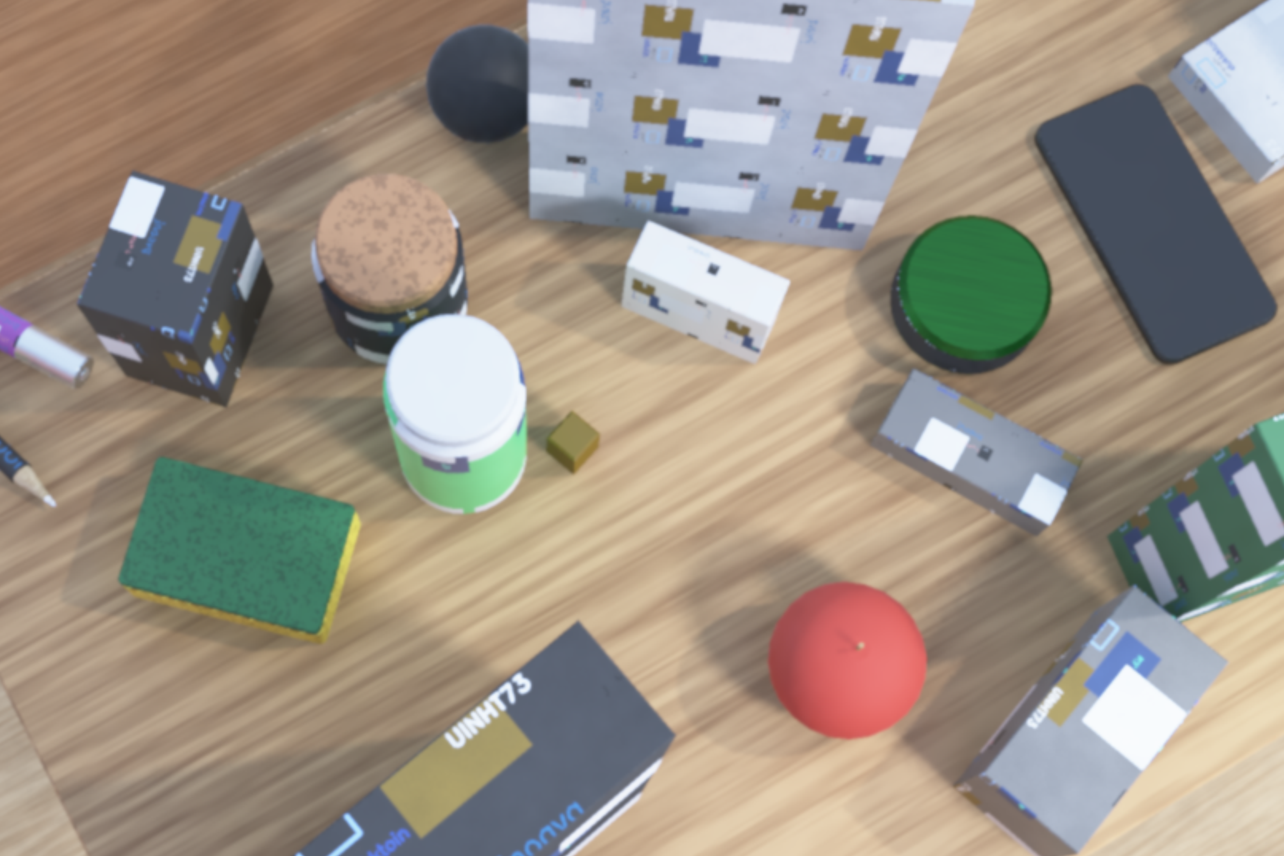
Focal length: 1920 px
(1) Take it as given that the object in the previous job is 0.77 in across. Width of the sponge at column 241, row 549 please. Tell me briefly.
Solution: 2.9 in wide.
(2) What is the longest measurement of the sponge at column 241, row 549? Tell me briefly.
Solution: Around 4.5 in, longest side.
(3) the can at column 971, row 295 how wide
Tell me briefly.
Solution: Close to 3.3 in.
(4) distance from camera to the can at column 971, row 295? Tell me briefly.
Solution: Roughly 41.5 in from the viewpoint.
